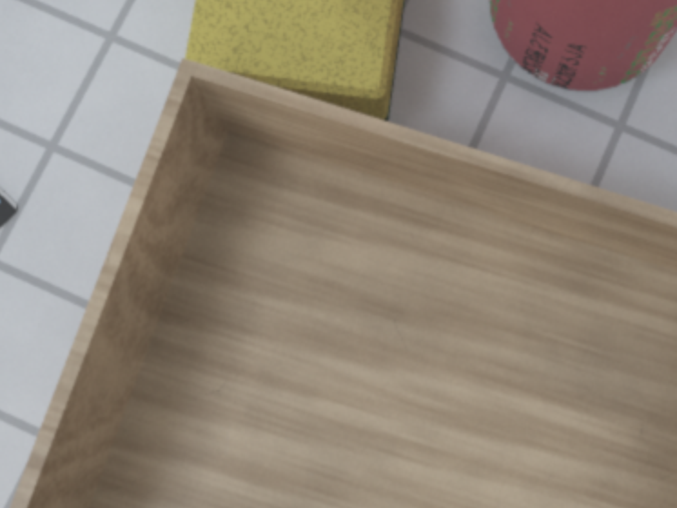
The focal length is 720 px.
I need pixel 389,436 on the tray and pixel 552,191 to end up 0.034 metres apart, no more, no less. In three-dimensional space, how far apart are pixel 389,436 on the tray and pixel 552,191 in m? Around 0.094 metres.
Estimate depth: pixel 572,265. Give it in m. Around 0.235 metres.
